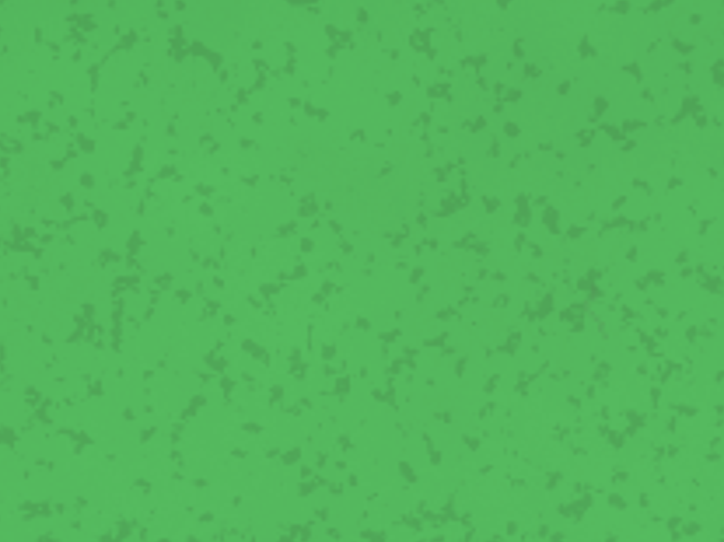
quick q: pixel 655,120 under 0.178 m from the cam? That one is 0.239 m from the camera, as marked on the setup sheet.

no

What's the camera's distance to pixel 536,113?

0.239 m

